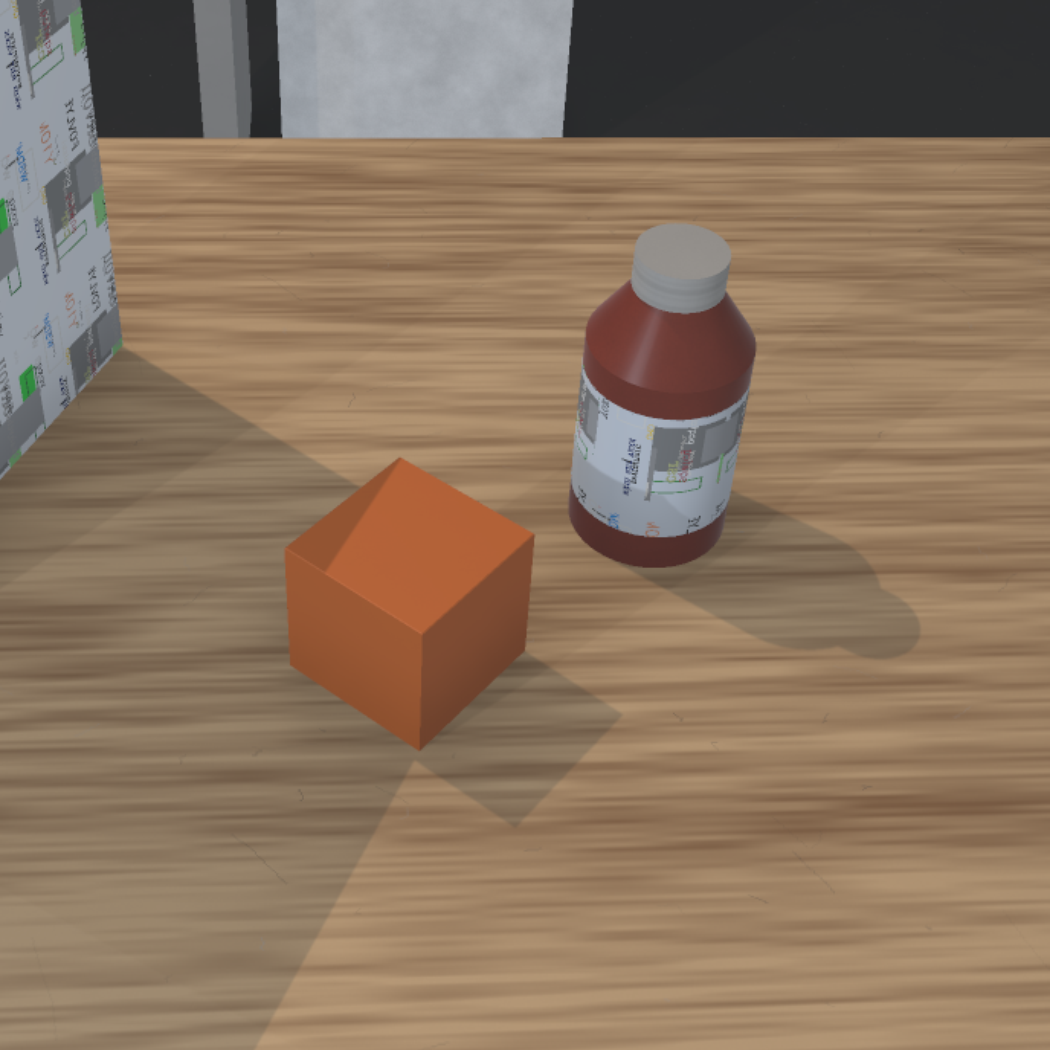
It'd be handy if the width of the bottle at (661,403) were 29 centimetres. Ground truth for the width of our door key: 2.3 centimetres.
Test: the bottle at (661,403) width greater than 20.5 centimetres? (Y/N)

N

